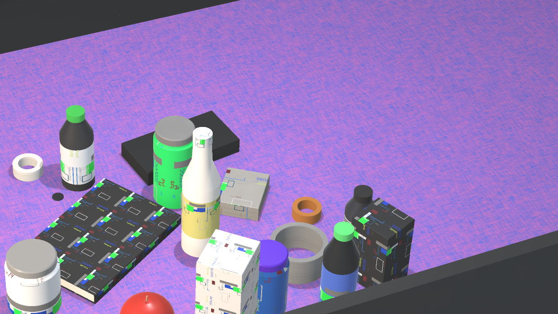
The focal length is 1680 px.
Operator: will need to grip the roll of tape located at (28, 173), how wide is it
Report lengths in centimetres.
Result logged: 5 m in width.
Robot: That 5 m doesn't fit this picture. I'd estimate 5 centimetres.
